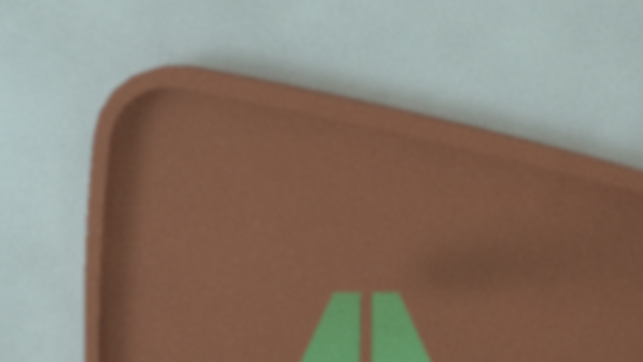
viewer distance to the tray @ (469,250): 16.4 centimeters.
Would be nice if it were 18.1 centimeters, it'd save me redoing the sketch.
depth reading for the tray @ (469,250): 16.4 centimeters.
